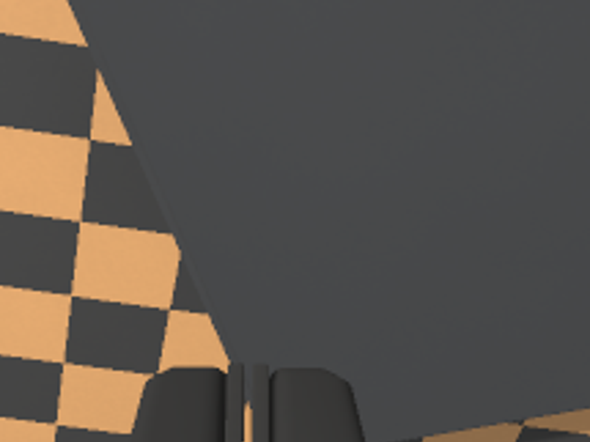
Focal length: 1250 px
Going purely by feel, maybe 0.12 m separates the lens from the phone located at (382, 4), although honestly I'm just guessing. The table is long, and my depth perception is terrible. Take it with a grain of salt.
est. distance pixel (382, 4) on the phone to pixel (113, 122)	0.041 m.
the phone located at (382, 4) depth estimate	0.14 m.
